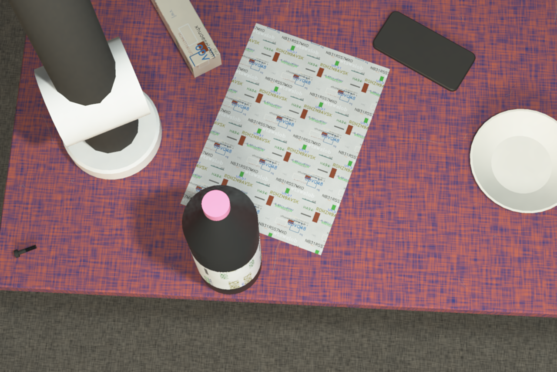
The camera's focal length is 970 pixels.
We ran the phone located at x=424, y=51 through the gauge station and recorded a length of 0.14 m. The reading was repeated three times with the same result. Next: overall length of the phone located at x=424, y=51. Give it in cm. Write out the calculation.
Real size = 14.0 cm (as stated)
So the length is 14.0 cm.
